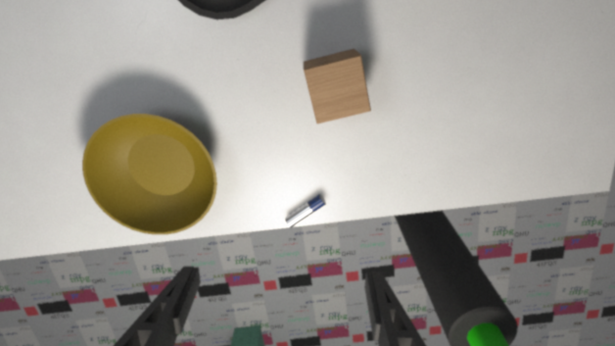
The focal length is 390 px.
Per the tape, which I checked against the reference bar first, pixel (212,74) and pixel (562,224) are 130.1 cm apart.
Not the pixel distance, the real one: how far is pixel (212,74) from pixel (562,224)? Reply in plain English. A string stretched from pixel (212,74) to pixel (562,224) would measure 130.1 cm.
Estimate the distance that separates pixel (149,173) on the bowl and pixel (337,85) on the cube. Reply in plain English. A straight line from pixel (149,173) on the bowl to pixel (337,85) on the cube would be 23 cm long.
